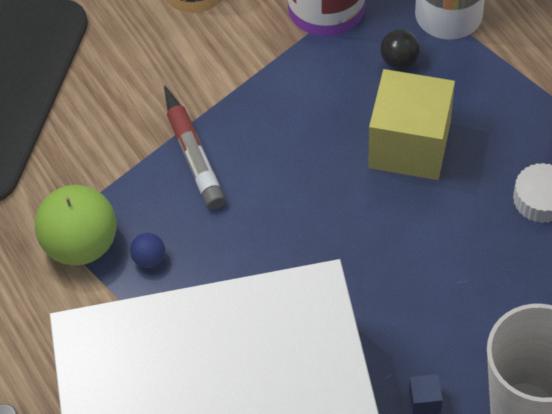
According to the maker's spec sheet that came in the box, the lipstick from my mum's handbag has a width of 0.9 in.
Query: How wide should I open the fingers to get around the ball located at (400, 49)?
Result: 1.3 in
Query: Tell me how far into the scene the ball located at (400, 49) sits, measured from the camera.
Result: 47.4 in
